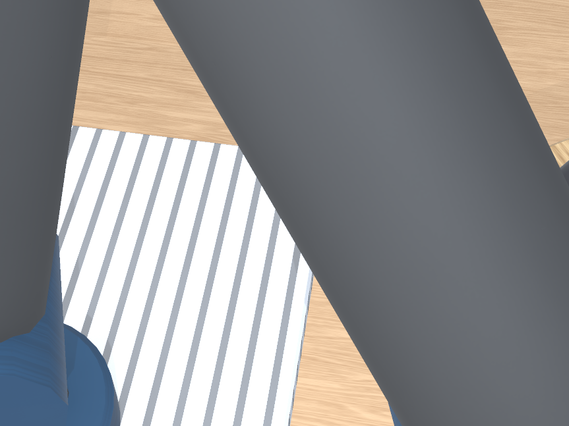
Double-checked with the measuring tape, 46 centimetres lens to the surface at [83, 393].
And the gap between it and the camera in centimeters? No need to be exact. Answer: 46 centimetres
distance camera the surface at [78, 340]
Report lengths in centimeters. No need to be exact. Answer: 48 centimetres
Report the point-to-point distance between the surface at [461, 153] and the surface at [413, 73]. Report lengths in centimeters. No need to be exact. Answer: 2 centimetres
